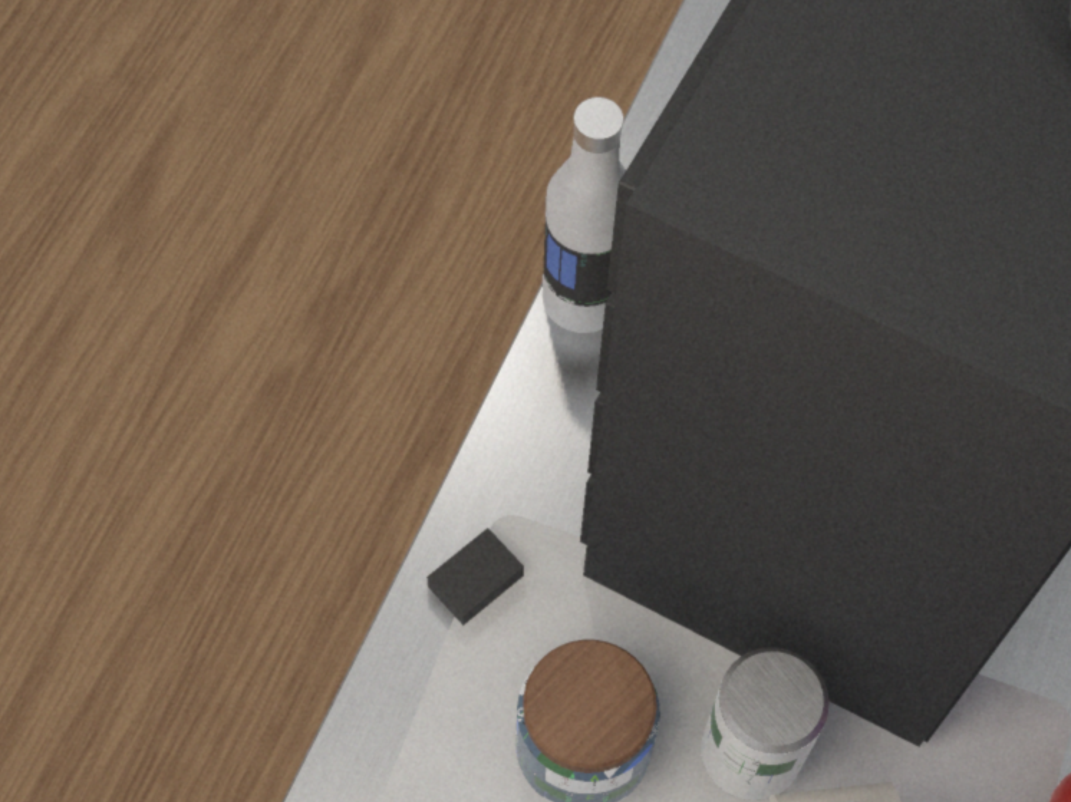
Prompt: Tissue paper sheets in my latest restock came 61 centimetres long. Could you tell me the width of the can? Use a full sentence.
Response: The physical width of the can comes out to 6 centimetres.

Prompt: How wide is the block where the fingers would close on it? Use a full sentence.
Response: The block measures 6 centimetres across.

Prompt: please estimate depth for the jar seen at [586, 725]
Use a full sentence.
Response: Seen from the camera, the jar seen at [586, 725] lies at a depth of 119 centimetres.

